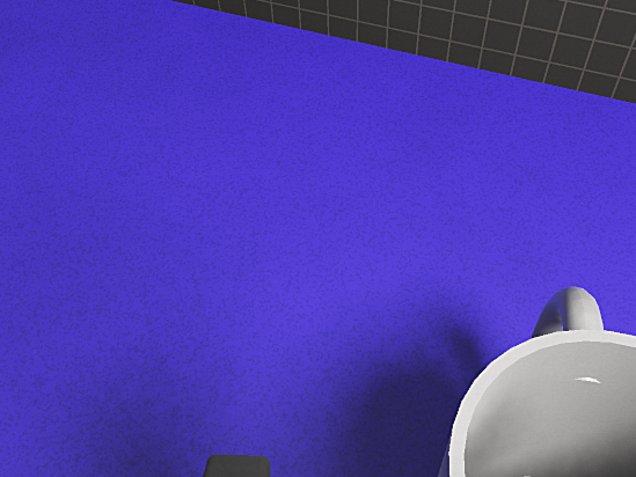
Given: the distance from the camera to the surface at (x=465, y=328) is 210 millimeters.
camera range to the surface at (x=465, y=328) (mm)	210
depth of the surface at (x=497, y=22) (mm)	492
